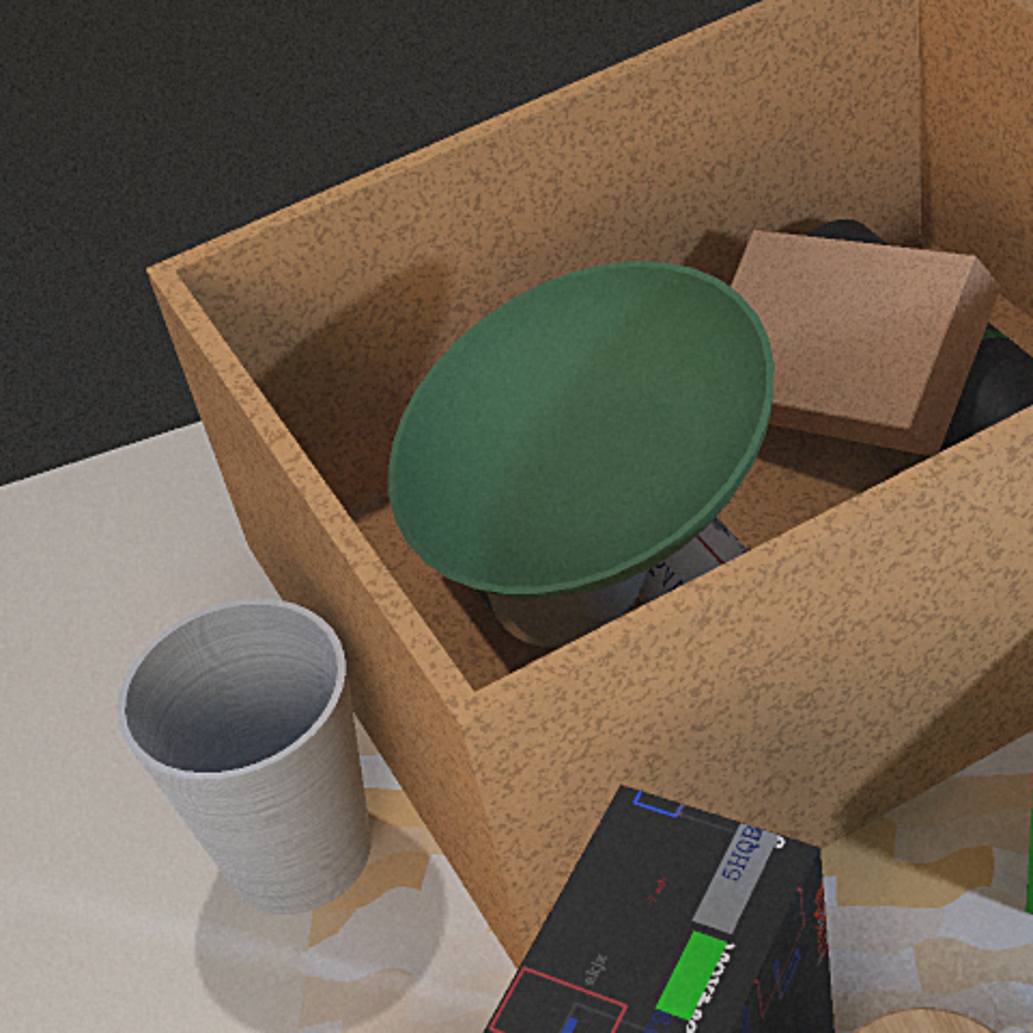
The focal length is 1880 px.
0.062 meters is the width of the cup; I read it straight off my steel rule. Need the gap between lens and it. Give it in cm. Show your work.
Actual size ≈ 6.2 cm, as given
Opposite edges: (181, 815), (349, 691)
Apparent size = √((349 − 181)² + (815 − 691)²) = 209 px
Distance = focal length × actual size / apparent size = 1880 × 6.2 / 209 = 55.8 cm
